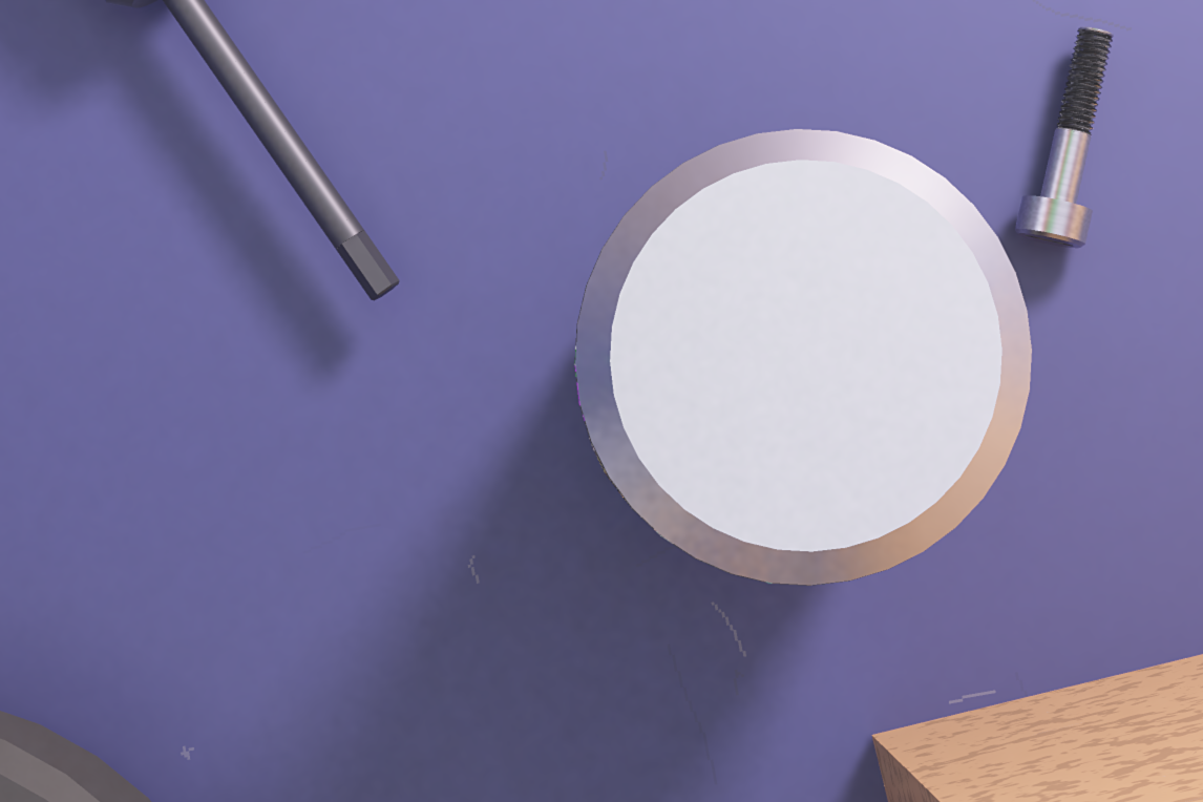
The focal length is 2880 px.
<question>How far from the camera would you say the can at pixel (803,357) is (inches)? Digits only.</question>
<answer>13</answer>
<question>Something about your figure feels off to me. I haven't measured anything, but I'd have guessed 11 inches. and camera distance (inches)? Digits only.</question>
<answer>13</answer>
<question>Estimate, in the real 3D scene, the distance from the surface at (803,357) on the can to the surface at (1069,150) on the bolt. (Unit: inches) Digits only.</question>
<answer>5.5</answer>
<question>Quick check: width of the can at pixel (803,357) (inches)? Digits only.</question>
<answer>2.1</answer>
